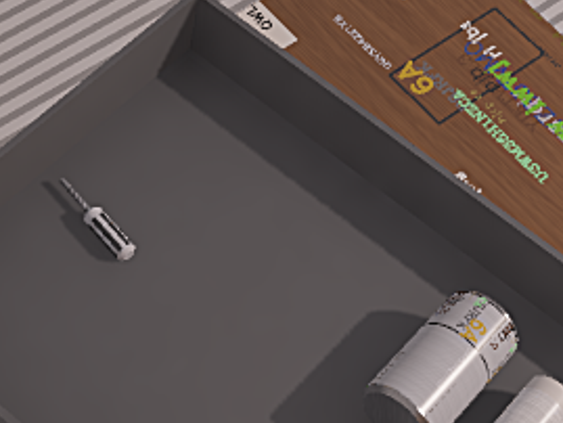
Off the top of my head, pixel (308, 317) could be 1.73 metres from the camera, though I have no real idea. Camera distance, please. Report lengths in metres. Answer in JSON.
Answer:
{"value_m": 1.46}
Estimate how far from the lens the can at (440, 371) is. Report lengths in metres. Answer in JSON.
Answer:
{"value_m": 1.37}
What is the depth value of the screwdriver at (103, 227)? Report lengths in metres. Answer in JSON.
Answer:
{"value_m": 1.46}
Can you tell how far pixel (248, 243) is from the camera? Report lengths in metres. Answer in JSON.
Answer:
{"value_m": 1.49}
